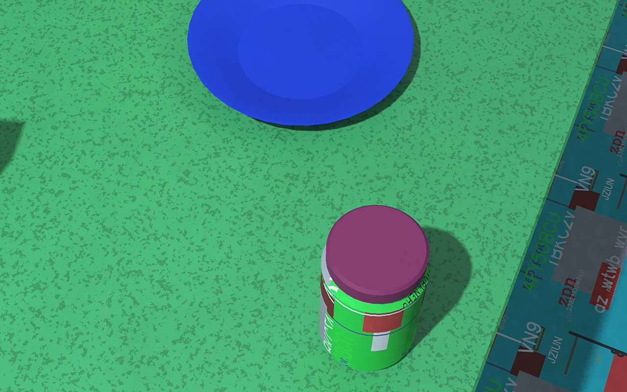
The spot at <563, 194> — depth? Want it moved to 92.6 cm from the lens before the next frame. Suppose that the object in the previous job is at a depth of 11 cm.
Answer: 162.5 cm
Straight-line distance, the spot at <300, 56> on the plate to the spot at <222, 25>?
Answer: 7 cm
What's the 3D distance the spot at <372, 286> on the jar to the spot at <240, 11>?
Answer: 33.8 cm
